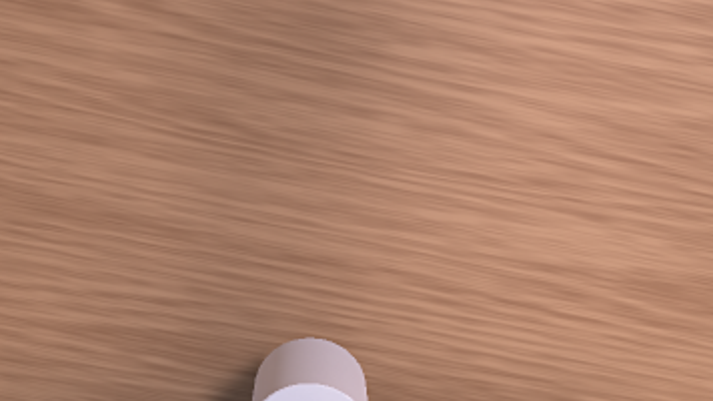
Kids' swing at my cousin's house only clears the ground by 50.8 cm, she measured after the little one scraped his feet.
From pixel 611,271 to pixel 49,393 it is 14.1 cm.
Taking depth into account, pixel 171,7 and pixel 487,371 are 11.4 cm apart.
